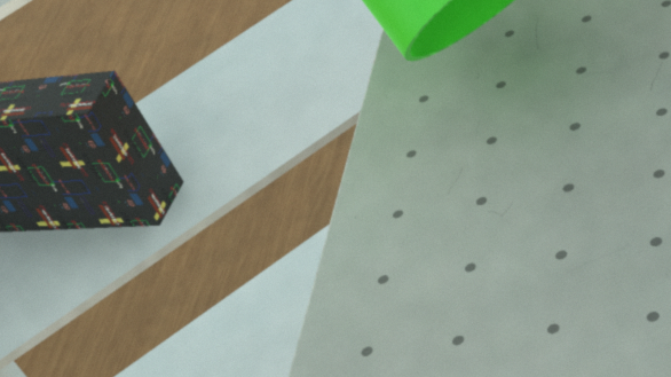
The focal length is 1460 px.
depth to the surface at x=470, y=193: 0.616 meters.
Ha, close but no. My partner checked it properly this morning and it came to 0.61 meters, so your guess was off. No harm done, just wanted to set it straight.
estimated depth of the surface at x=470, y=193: 0.61 meters.
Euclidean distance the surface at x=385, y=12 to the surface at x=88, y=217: 0.874 meters.
